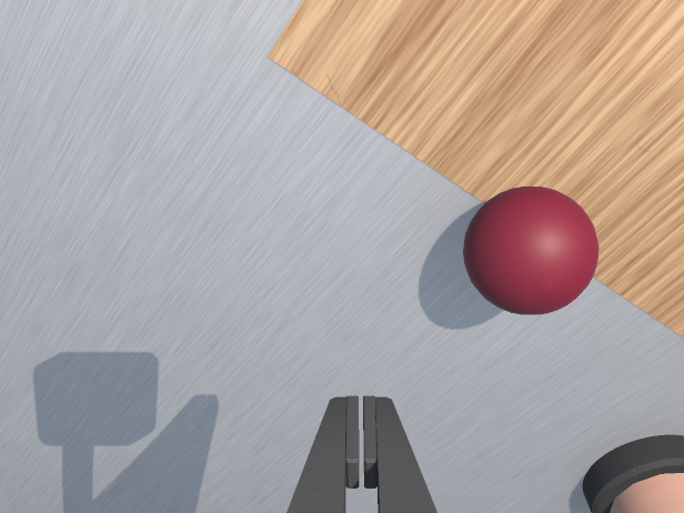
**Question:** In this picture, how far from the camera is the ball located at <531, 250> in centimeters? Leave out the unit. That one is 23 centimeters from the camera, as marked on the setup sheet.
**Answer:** 23

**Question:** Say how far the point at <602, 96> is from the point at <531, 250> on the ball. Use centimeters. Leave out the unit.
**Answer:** 7.9

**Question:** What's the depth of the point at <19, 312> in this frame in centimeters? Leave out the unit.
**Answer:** 31.2

